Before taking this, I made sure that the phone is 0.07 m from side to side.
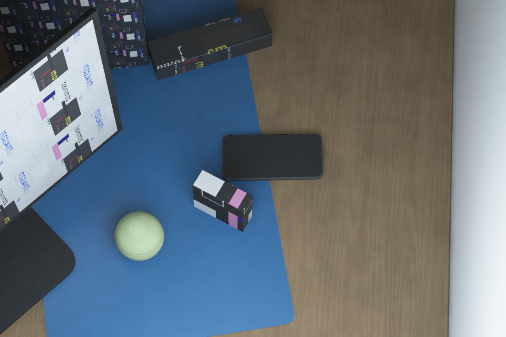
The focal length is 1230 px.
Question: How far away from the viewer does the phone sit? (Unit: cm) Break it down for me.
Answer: Physical span: about 7.0 cm (from the question)
Endpoints: (272, 134), (273, 180)
Apparent span = sqrt((273 - 272)^2 + (180 - 134)^2) = 46 px
Distance from the camera = focal length * physical span / apparent span = 1230 * 7.0 / 46 = 187.2 cm
